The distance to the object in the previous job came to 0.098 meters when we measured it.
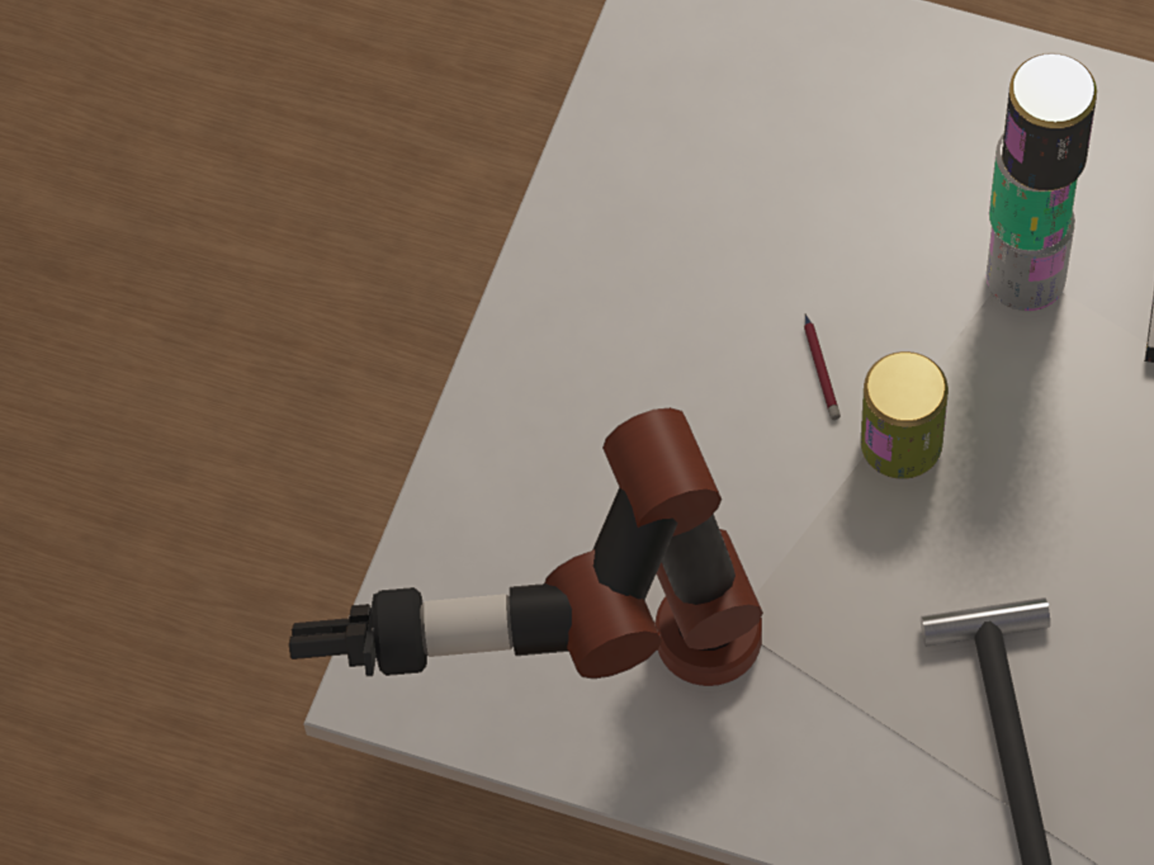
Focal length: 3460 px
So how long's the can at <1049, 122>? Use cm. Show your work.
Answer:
Depth ≈ 293.3 cm
Edges: (1037, 190), (1059, 54)
Apparent span = sqrt((1059 - 1037)^2 + (190 - 54)^2) = 138 px
Physical span = depth * apparent span / focal length = 293.3 * 138 / 3460 = 11.7 cm
